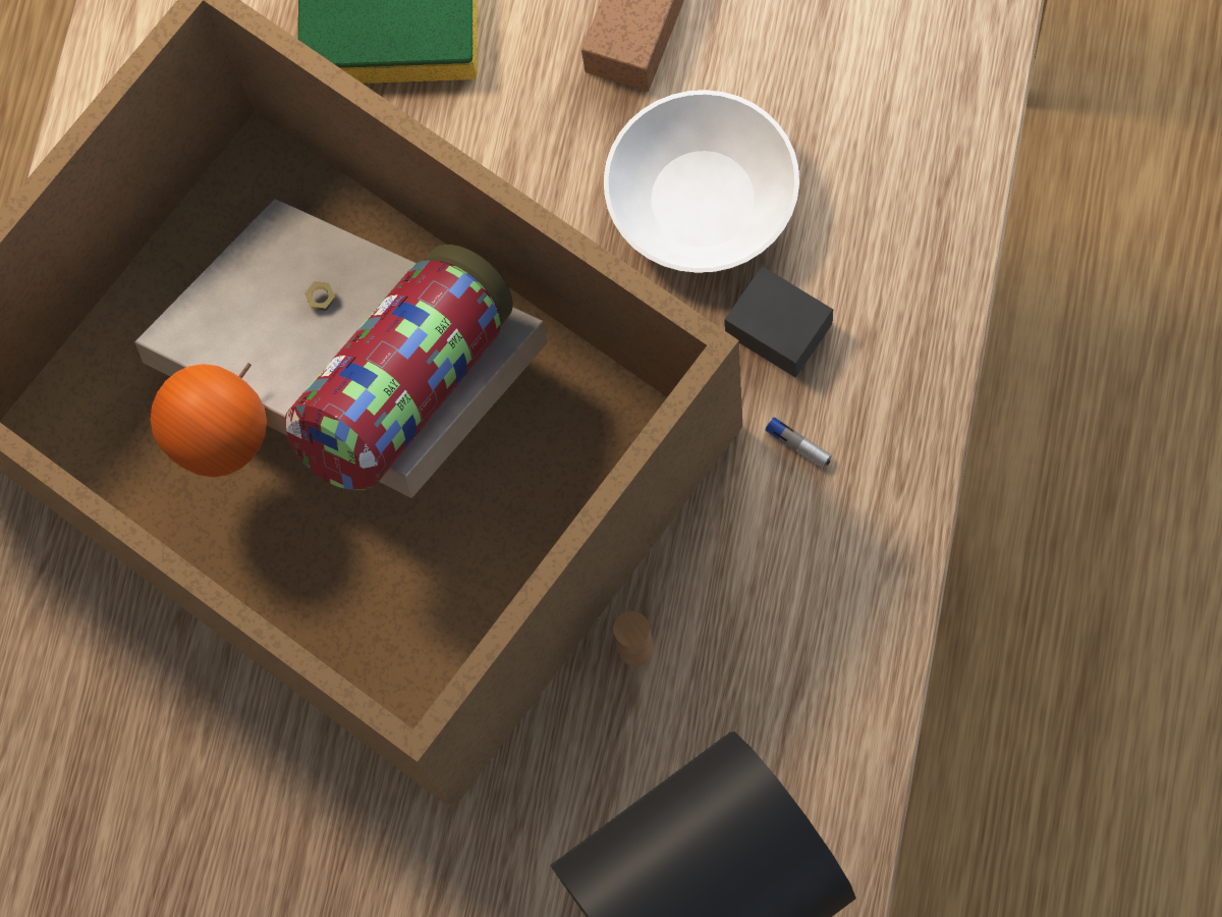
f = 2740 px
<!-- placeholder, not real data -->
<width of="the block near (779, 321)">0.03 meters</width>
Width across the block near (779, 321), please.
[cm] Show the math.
Depth ≈ 171.0 cm
Edge pixels: (740, 297), (816, 345)
Size in the image = √((816 − 740)² + (345 − 297)²) = 90 px
Real size = depth × size in the image / focal length = 171.0 × 90 / 2740 = 5.6 cm
